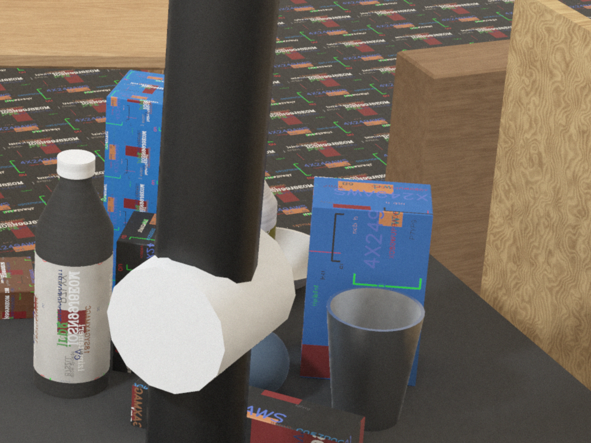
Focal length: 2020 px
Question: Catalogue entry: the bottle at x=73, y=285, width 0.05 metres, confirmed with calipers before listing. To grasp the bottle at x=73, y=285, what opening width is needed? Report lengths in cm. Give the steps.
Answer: Physical size ≈ 5.0 cm, as given
No estimate is needed, so the answer is 5.0 cm.
